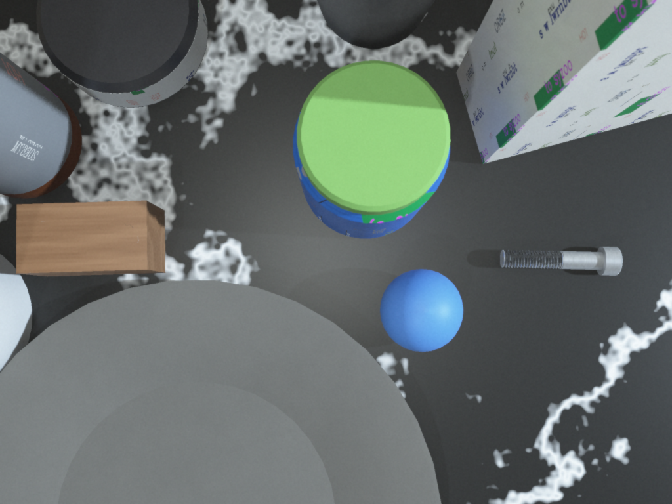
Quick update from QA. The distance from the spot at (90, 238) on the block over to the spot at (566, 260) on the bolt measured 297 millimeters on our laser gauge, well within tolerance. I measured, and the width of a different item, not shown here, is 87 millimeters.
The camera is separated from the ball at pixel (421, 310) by 405 millimeters.
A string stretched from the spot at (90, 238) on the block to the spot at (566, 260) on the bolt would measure 297 millimeters.
